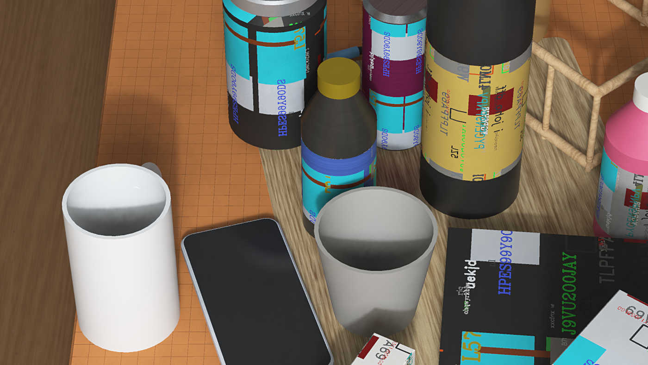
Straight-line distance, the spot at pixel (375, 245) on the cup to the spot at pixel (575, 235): 0.14 m.
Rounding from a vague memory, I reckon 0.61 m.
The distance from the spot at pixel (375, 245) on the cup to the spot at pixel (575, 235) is 0.14 m.
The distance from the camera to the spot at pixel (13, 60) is 2.65 m.
